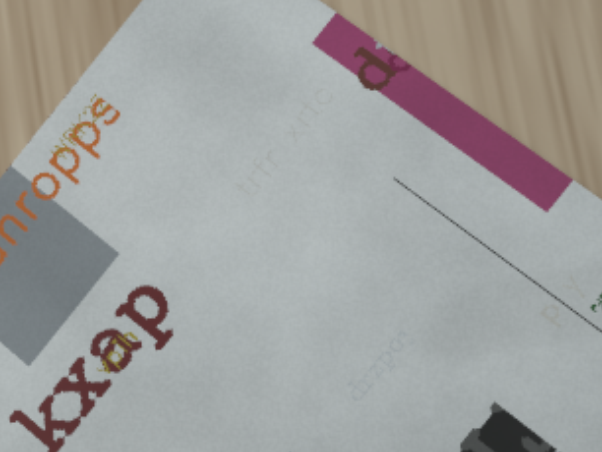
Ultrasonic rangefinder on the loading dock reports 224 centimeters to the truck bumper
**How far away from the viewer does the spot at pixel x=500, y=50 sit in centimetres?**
17

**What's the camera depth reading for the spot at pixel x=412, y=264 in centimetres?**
16

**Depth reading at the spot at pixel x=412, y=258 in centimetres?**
16

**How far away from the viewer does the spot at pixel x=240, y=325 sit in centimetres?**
16

